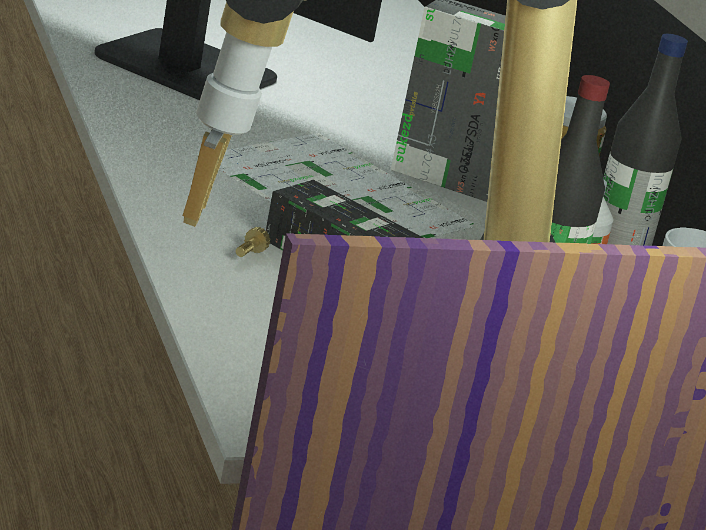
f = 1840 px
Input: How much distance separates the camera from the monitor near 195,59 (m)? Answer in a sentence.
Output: The distance from the camera to the monitor near 195,59 is 2.55 m.
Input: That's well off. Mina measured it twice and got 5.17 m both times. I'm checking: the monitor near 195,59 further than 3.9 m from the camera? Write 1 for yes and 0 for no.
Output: 1
